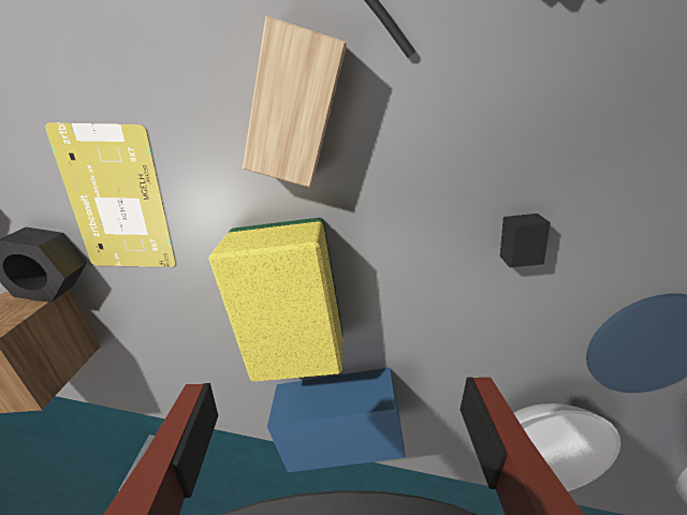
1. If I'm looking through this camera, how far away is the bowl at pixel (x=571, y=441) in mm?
291 mm
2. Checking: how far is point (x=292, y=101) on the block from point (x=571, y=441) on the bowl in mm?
332 mm
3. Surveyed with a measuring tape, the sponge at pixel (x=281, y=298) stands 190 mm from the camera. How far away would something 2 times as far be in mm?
380 mm
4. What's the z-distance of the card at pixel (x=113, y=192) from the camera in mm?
203 mm
